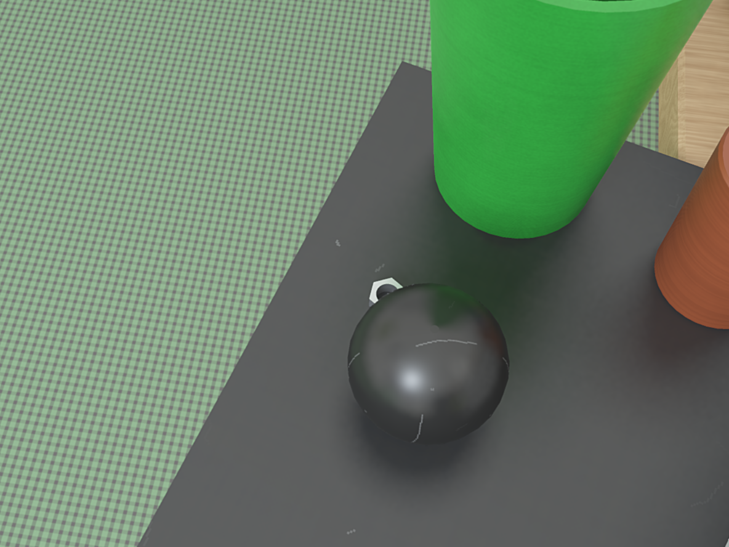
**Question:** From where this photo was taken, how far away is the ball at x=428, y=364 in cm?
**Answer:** The camera is 24.3 centimeters from the ball at x=428, y=364.

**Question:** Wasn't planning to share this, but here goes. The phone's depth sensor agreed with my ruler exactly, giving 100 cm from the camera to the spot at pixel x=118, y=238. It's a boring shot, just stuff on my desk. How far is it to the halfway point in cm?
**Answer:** That would be 50 centimeters.

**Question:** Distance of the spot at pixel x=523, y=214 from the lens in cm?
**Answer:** Depth: 29.2 centimeters.

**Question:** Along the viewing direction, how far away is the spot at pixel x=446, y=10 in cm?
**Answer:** That's 23.4 centimeters.

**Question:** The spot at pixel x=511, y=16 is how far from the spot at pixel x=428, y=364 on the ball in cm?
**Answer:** 8.4 centimeters

